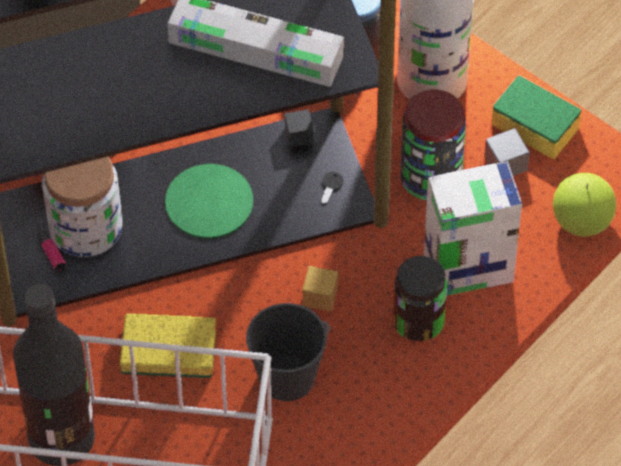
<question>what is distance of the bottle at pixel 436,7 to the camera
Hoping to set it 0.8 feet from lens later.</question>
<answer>10.5 feet.</answer>
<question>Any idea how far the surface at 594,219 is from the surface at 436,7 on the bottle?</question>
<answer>1 foot.</answer>
